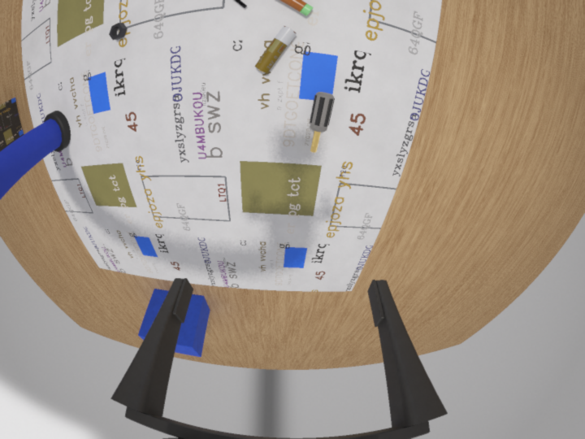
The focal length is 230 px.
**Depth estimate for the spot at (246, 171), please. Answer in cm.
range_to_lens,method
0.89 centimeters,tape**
Roughly 37.4 centimeters. The 0.89 centimeters figure must have the wrong number or unit.

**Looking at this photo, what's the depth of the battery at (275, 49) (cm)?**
23.5 centimeters

